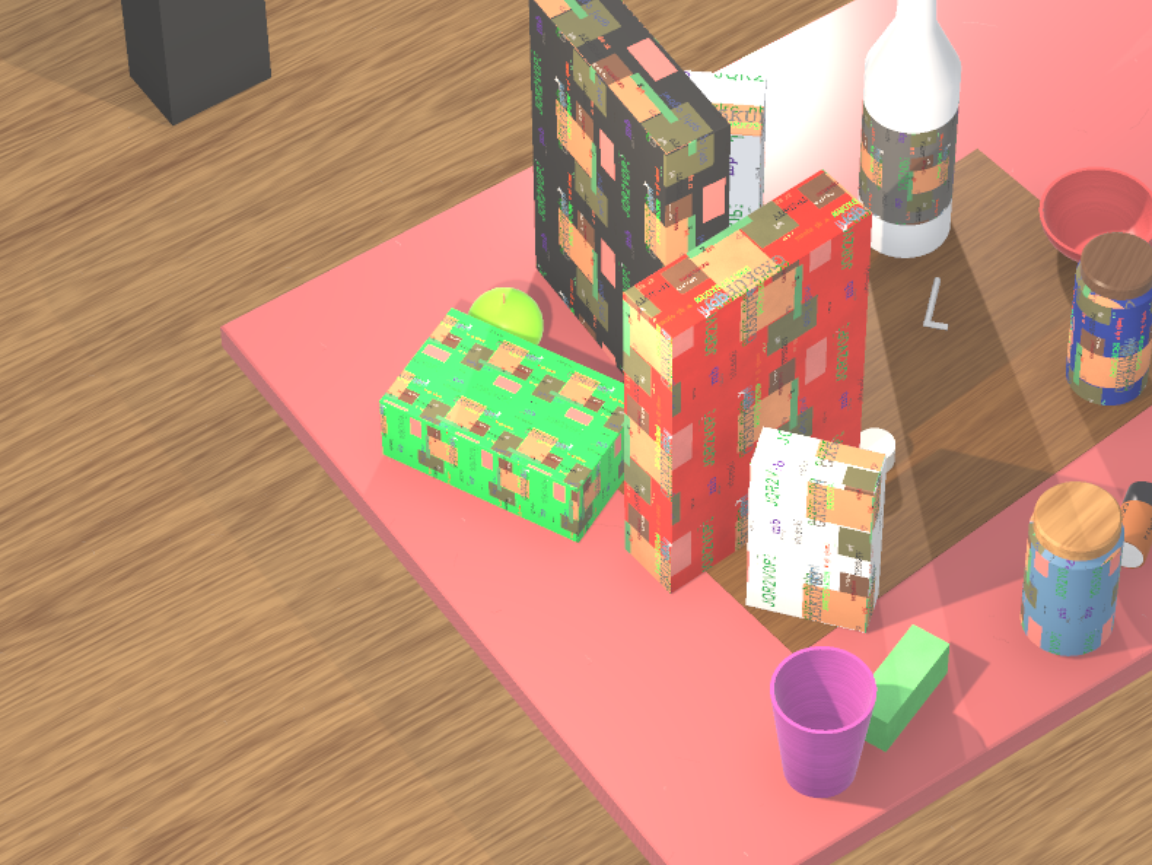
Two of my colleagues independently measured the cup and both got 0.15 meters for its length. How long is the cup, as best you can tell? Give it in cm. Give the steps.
Real span = 15.0 cm (your figure)
No estimate is needed, so the answer is 15.0 cm.
